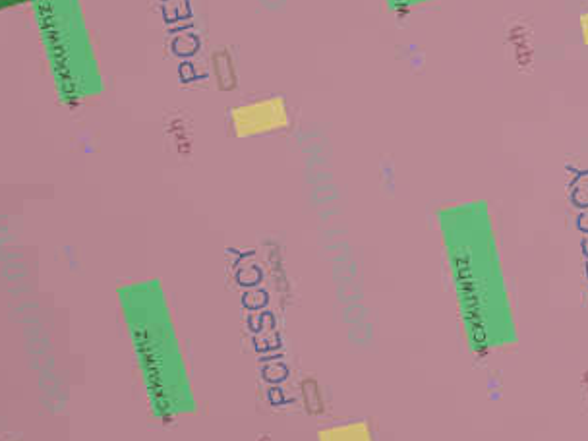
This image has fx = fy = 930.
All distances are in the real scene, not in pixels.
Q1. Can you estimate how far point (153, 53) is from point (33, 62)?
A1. 25 millimetres

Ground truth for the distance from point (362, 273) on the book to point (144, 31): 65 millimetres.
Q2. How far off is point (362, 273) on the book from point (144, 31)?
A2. 65 millimetres

